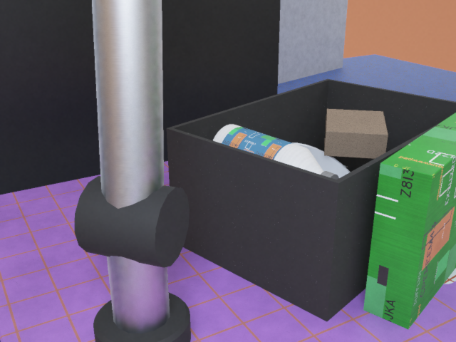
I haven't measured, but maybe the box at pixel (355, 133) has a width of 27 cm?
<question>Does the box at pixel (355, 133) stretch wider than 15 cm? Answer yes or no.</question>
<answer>no</answer>
